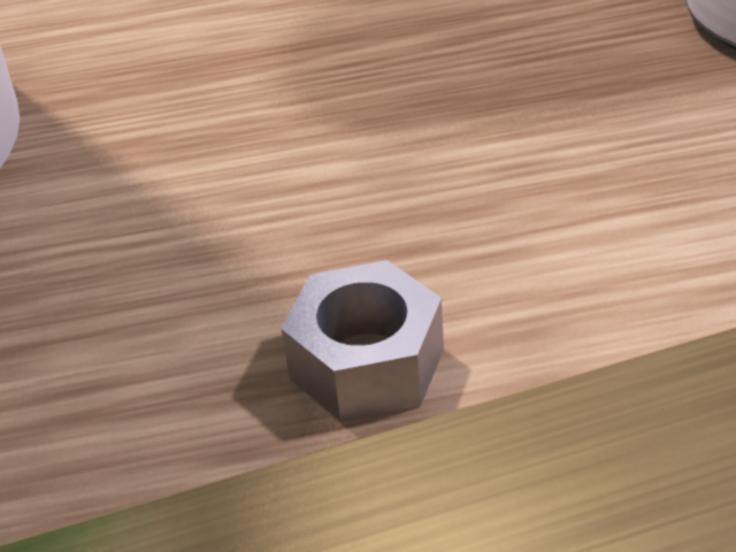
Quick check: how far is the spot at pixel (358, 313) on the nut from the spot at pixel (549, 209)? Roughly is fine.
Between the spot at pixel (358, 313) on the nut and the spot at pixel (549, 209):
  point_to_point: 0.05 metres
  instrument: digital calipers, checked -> 0.05 metres
